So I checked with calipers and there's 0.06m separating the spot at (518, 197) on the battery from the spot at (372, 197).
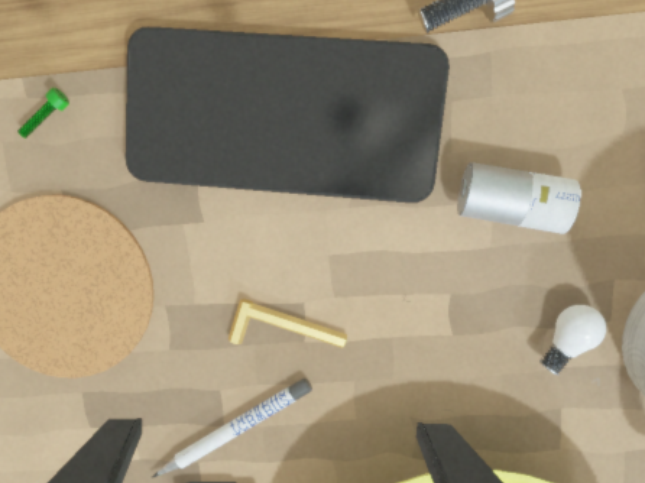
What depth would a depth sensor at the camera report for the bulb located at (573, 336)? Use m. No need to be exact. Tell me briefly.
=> 0.29m.
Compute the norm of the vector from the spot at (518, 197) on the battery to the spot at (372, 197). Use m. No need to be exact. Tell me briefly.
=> It's 0.06m.
